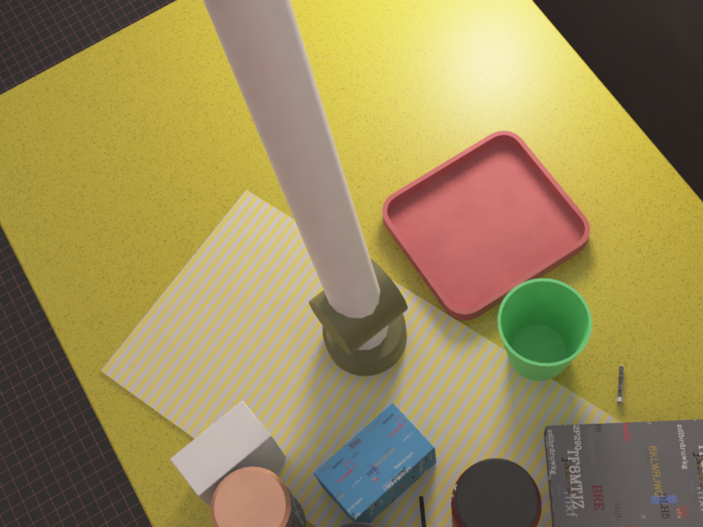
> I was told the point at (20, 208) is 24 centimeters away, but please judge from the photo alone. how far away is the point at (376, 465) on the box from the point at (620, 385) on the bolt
Around 27 centimeters.
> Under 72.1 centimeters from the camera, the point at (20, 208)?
Nope.
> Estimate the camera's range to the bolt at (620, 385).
Around 108.4 centimeters.
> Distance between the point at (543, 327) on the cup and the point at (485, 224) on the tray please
Around 13.6 centimeters.
